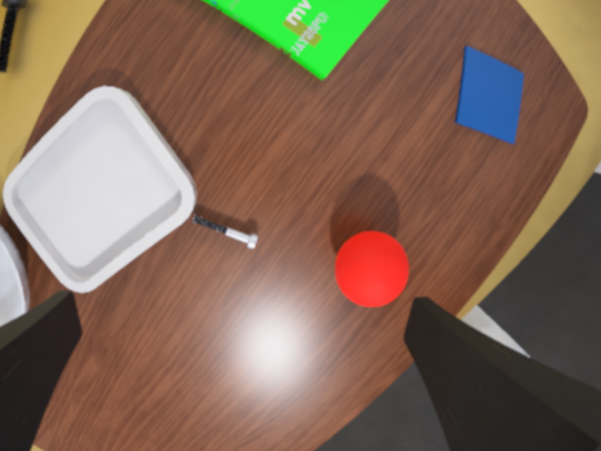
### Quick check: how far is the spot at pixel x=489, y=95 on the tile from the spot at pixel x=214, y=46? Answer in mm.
188 millimeters

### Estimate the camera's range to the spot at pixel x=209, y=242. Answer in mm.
220 millimeters

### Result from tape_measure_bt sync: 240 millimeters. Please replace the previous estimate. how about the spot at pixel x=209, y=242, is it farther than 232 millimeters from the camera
yes

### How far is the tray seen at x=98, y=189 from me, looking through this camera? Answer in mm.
214 millimeters

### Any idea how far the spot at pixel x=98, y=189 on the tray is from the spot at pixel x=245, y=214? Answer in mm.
107 millimeters

